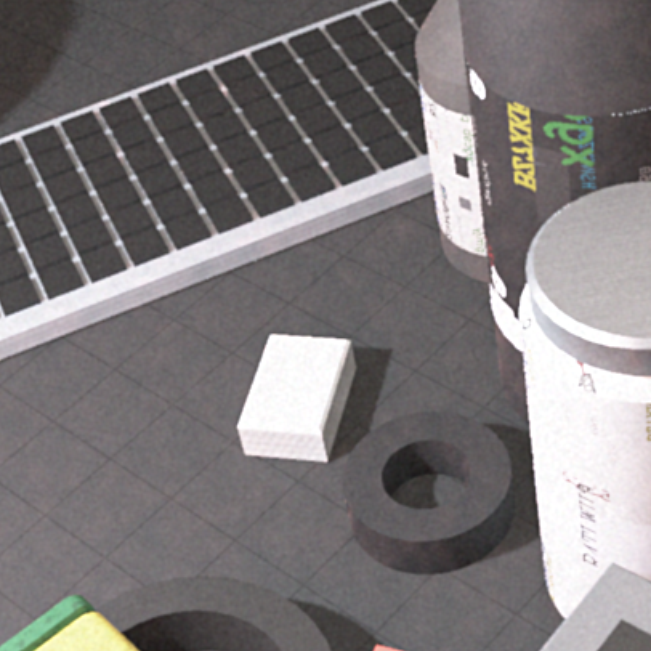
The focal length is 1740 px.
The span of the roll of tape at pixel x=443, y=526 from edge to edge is 5.8 cm.
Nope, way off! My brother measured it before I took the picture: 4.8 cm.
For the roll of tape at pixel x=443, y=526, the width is 4.8 cm.
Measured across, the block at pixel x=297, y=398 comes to 2.9 cm.
